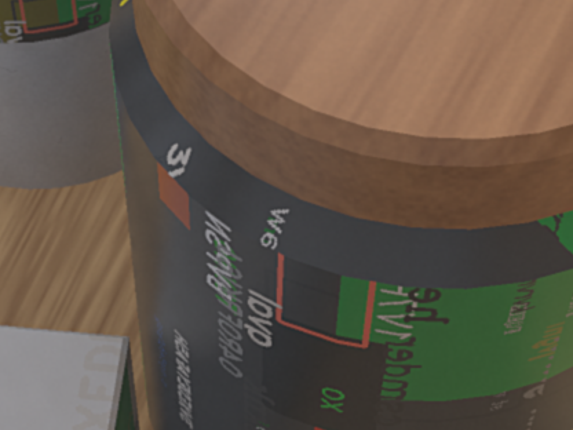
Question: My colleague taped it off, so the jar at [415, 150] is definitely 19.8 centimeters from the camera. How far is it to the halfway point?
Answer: 9.9 centimeters

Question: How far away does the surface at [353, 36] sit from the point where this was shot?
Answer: 20.7 centimeters

